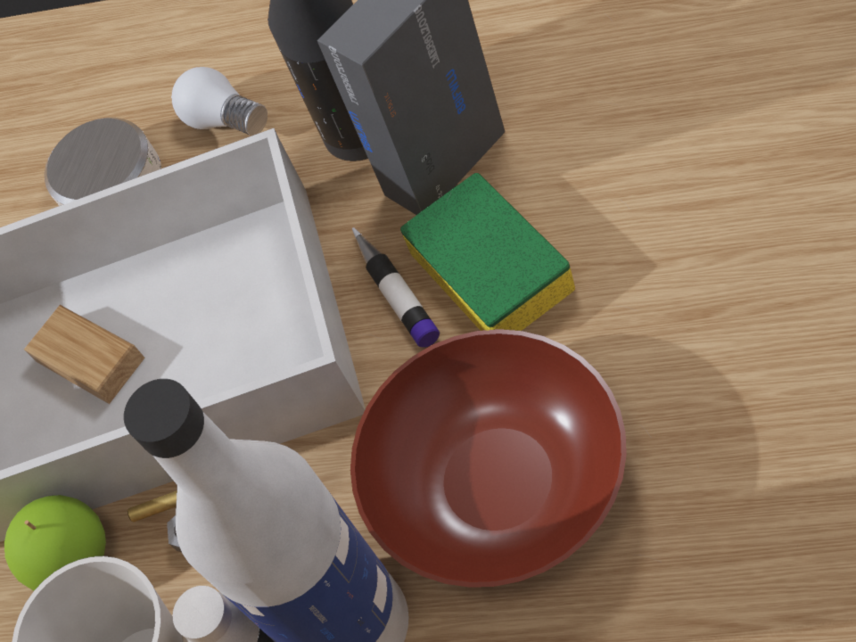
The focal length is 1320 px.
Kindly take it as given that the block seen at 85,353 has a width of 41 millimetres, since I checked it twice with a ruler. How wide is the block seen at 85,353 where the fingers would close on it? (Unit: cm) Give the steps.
True size = 4.1 cm (given)
There's nothing to calculate: the width is 4.1 cm.
